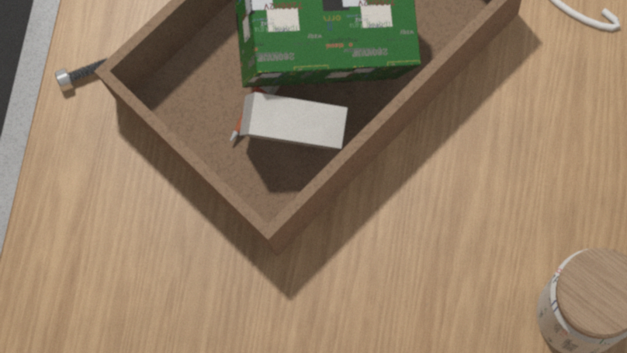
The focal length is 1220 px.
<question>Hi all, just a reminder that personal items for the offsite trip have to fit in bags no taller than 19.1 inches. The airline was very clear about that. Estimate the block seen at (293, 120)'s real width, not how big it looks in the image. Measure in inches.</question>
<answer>about 1.4 inches</answer>
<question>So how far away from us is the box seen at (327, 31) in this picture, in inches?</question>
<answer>about 38.2 inches</answer>
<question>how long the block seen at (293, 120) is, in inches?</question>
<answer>about 3.2 inches</answer>
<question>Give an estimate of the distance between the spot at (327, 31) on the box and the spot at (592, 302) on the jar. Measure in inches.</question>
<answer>about 11.7 inches</answer>
